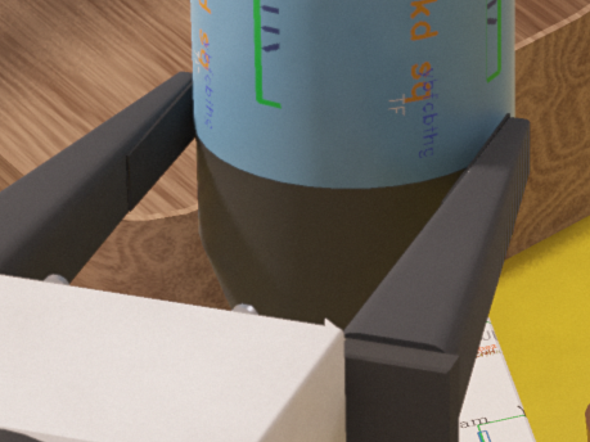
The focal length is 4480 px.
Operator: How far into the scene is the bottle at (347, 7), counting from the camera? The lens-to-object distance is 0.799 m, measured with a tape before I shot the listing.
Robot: Depth: 0.799 m.
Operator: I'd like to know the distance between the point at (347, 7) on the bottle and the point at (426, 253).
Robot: I get 0.052 m.
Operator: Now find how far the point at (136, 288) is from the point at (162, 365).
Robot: I get 0.573 m.
